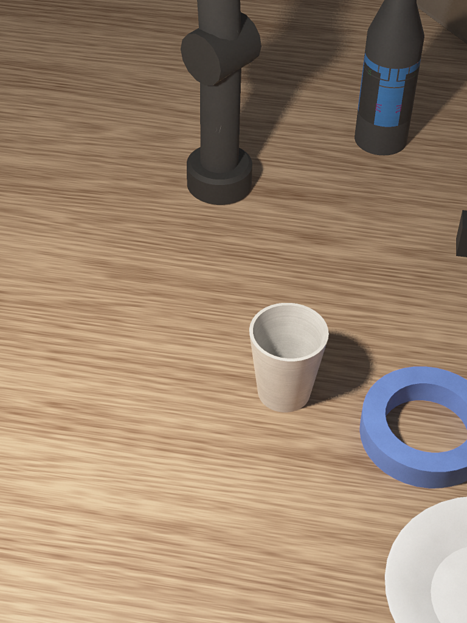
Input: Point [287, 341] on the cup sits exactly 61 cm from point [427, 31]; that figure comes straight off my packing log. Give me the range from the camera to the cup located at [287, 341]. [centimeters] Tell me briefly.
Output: The camera is separated from the cup located at [287, 341] by 100.9 cm.
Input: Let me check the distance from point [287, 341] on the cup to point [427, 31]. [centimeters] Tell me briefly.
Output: As the crow flies, point [287, 341] on the cup to point [427, 31] is 61 cm.
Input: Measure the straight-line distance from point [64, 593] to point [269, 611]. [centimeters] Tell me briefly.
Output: The vector from point [64, 593] to point [269, 611] has a length of 16.1 cm.
